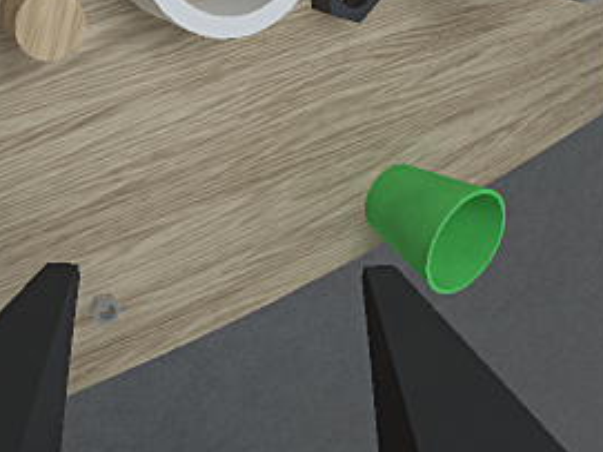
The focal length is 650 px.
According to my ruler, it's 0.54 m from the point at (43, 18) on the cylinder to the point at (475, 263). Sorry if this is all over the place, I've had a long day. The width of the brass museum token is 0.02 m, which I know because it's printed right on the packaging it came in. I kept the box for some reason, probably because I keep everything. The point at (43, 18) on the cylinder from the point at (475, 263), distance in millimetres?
540 millimeters

